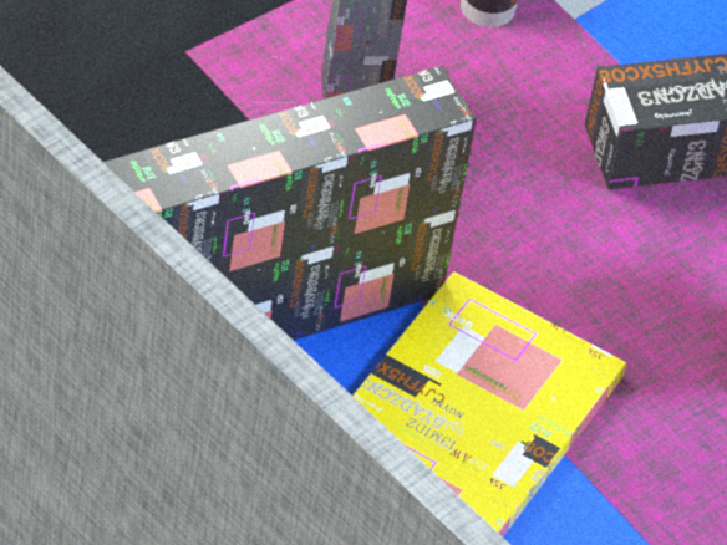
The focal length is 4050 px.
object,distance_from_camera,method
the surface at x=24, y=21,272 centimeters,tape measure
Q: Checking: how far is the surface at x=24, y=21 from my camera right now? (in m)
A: 2.72 meters
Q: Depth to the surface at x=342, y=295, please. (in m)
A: 2.54 meters
